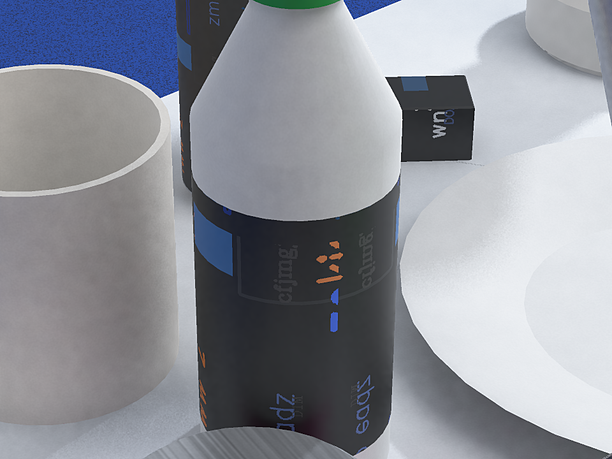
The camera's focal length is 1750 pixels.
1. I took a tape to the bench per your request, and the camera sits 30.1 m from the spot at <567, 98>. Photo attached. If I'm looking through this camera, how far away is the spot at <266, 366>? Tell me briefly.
Roughly 20.2 in.
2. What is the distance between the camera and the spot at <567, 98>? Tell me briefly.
About 30.1 in, going by the photo. Is 30.1 m a typo?
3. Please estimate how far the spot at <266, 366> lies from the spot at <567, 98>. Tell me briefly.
Straight line: 11.7 in.
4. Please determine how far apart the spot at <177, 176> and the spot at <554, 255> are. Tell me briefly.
That's roughly 6.2 in.
